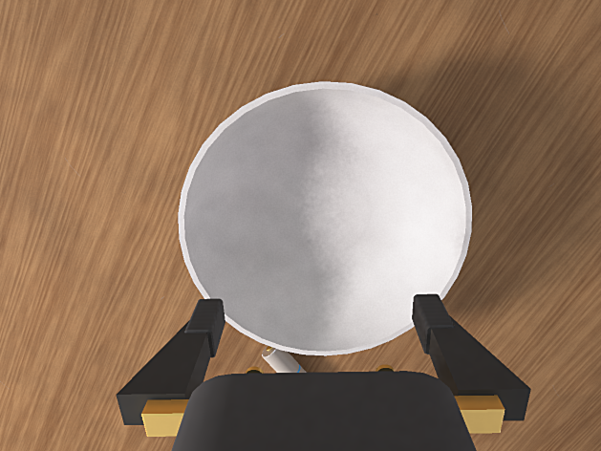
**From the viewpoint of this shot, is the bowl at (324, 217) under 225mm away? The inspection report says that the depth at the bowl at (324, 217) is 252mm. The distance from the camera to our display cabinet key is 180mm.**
No.

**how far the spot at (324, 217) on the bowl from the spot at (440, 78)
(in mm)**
98

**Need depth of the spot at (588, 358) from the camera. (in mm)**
291

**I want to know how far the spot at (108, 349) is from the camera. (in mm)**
292

